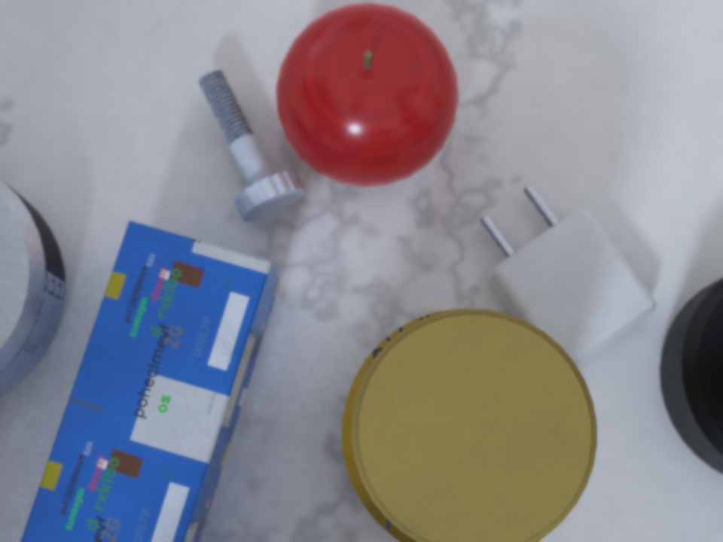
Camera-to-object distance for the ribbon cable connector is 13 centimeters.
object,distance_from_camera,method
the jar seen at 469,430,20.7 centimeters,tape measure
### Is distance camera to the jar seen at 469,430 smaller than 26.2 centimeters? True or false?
true

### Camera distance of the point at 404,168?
27.6 centimeters

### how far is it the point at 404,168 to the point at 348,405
7.6 centimeters

